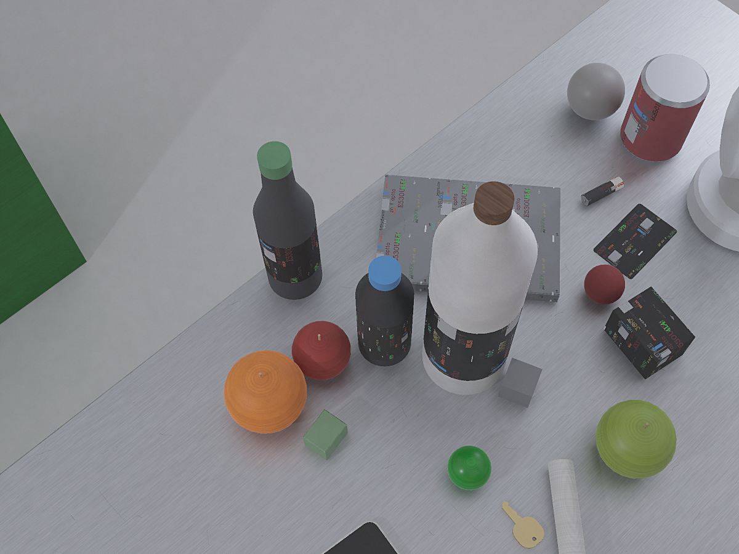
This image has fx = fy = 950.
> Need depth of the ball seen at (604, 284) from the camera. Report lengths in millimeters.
991 mm
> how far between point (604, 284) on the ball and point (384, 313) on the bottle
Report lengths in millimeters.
255 mm
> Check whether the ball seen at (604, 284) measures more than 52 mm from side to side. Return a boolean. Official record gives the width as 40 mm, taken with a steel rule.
False
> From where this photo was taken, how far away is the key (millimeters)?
877 mm
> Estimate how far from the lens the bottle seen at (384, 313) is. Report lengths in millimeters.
854 mm
